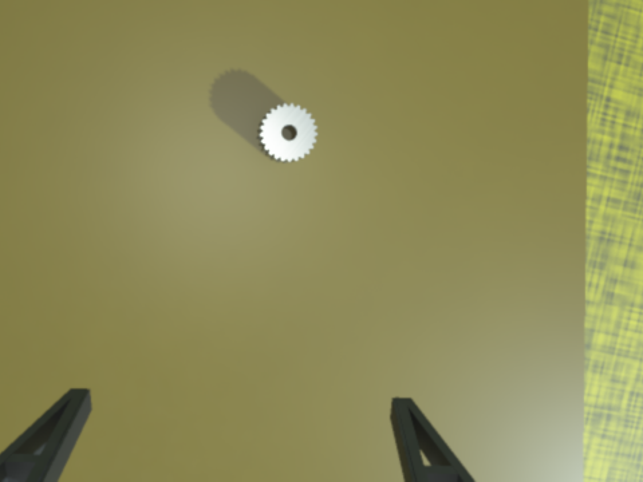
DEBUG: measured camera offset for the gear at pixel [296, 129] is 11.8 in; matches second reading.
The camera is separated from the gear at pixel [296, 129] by 11.8 in.
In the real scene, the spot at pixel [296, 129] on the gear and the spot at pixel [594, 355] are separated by 8.1 in, point to point.
